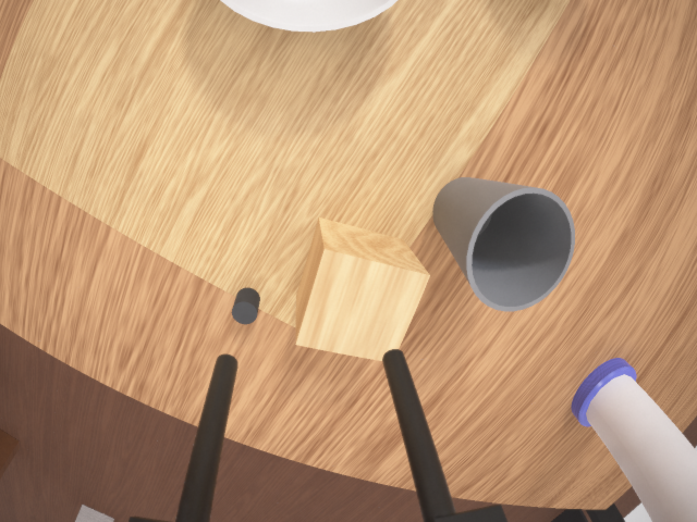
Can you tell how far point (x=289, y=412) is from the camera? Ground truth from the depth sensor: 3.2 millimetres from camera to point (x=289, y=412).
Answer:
3.2 millimetres can't be right. It looks like about 323 millimetres.
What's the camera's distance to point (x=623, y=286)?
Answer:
320 millimetres
